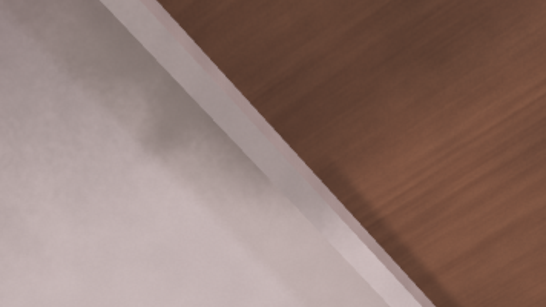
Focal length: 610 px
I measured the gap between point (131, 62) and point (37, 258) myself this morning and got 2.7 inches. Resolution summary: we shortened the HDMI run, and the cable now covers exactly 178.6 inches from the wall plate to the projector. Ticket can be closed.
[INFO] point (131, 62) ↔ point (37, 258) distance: 2.7 inches
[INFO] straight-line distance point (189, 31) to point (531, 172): 4.5 inches
